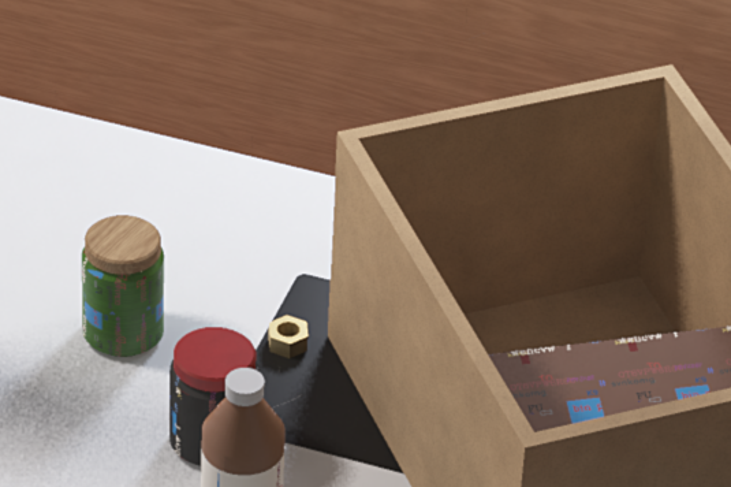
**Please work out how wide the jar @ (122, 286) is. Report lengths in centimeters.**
Somewhere near 7 cm.

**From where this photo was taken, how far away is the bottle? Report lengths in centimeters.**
The camera is 280 cm from the bottle.

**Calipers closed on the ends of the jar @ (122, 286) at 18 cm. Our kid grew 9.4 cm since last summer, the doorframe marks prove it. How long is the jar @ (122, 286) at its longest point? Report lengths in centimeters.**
Using the given value, 18 cm.

